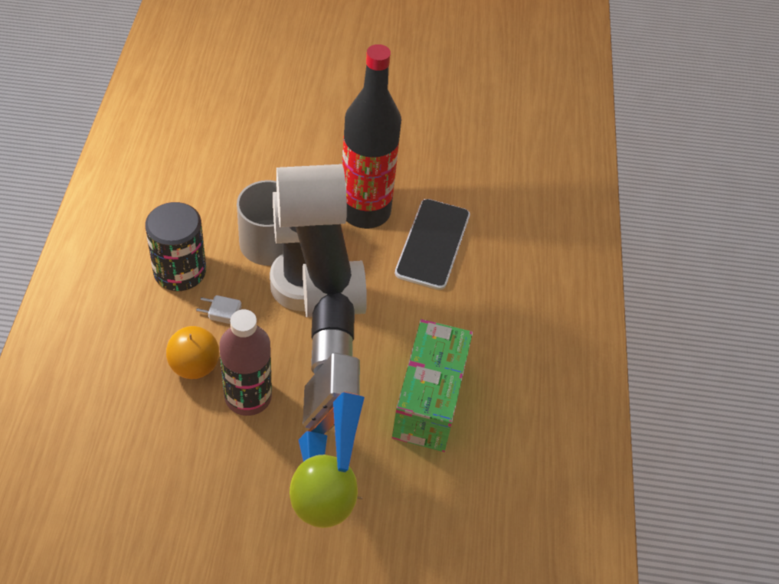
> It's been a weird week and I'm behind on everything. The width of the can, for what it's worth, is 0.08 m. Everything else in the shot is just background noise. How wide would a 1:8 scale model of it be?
0.01 m
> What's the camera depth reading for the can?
1.55 m
